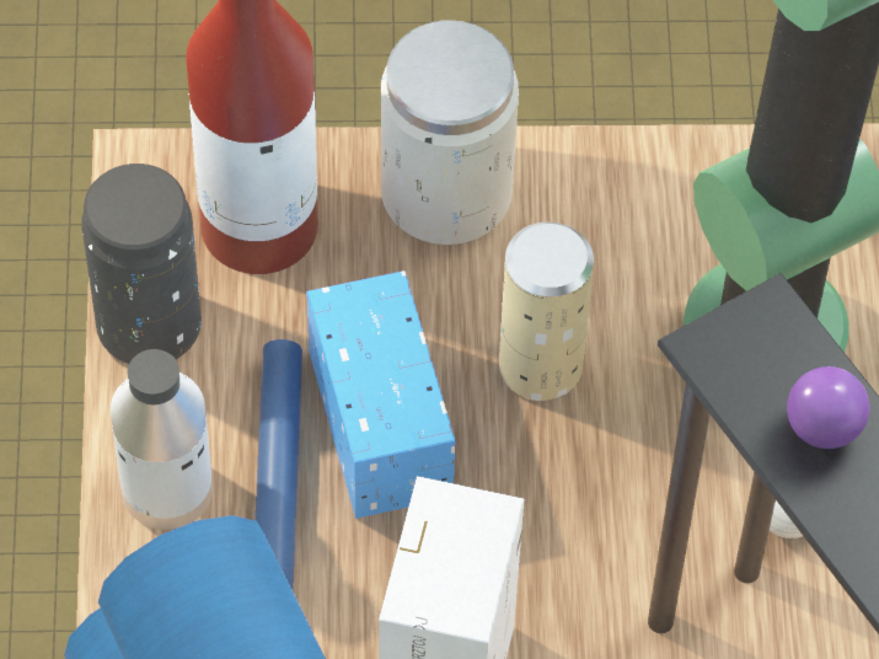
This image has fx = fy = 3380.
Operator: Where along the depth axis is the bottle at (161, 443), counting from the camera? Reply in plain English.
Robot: The depth at the bottle at (161, 443) is 6.5 ft.
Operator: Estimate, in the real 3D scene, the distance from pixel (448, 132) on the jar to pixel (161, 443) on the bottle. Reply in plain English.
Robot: The vector from pixel (448, 132) on the jar to pixel (161, 443) on the bottle has a length of 0.9 ft.
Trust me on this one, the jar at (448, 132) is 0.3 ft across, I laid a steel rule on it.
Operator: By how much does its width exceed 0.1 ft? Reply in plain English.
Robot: Going by the figure you gave, it's 0.2 ft.
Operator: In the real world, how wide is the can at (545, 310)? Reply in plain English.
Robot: The width of the can at (545, 310) is 0.2 ft.
